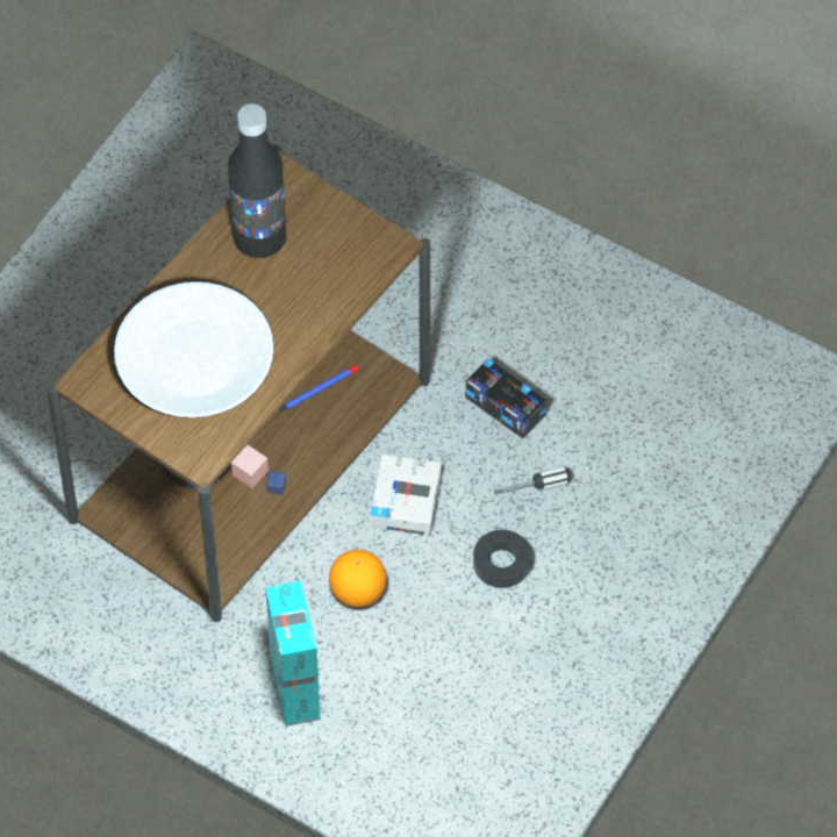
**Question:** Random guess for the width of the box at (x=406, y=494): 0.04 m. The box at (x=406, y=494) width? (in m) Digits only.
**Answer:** 0.07

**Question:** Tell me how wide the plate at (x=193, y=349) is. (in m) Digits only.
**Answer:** 0.17

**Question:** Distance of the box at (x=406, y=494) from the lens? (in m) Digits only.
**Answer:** 4.33

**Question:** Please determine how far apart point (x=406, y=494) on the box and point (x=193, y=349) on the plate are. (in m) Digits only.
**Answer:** 0.36

